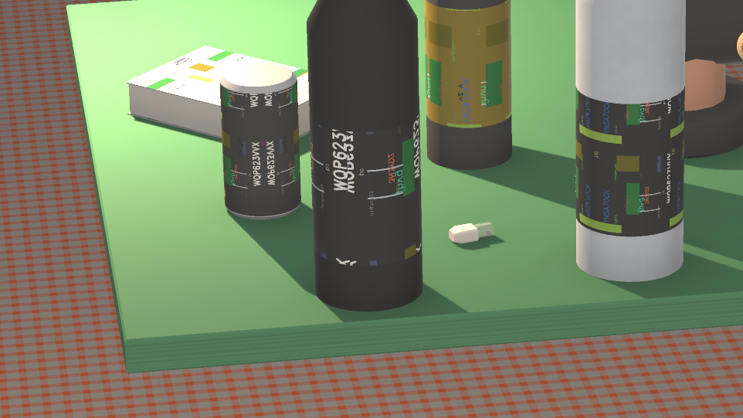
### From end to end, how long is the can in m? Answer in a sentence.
It's about 0.13 m long.

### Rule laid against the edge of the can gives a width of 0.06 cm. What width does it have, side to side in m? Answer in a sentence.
I think there's been a mix-up: it looks like 0.06 m, not 0.06 cm.

